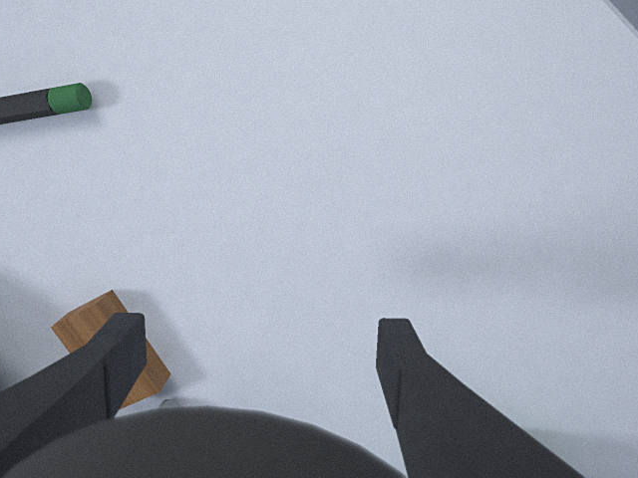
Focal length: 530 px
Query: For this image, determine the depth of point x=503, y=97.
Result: Roughly 18.8 cm
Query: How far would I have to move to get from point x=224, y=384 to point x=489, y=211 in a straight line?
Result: Roughly 13.8 cm
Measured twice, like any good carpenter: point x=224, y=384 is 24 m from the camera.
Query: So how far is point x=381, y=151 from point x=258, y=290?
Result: Roughly 7.7 cm
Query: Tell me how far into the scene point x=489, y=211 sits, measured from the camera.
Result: Roughly 20.2 cm
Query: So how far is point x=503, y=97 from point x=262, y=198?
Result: Roughly 9.6 cm
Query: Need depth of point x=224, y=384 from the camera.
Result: It looks closer to 24.2 cm, so I'd double-check that 24 m.
